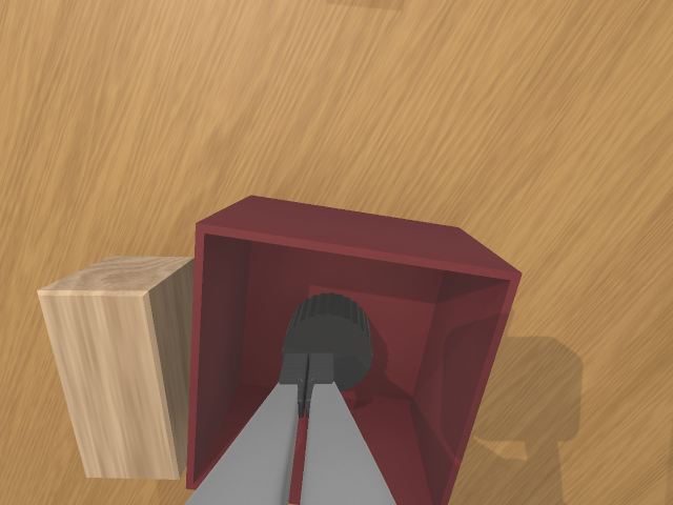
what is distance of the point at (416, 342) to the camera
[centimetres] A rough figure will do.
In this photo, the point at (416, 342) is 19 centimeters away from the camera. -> 19
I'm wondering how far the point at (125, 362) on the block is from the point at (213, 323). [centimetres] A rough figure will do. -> 5
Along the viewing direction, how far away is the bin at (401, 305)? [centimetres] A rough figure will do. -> 18
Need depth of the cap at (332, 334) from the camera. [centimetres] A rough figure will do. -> 16
